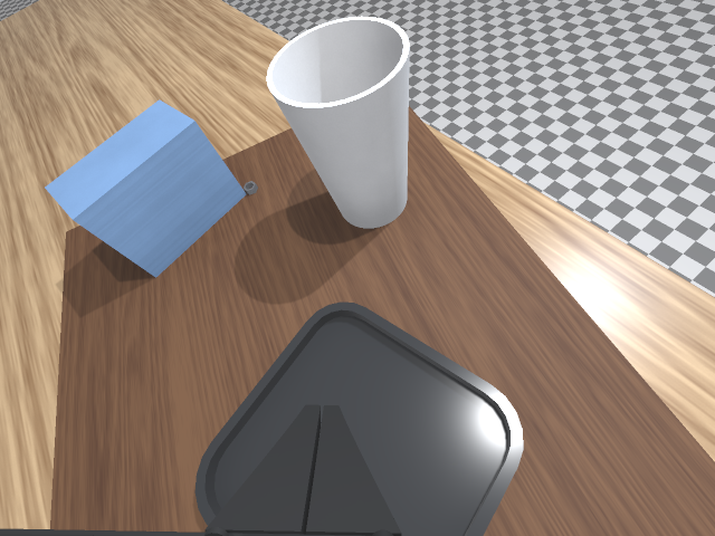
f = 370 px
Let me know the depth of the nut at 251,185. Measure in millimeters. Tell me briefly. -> The camera is separated from the nut at 251,185 by 306 mm.
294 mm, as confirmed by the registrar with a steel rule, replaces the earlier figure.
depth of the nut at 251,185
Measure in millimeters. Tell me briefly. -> The nut at 251,185 has a depth from the camera of 294 mm.
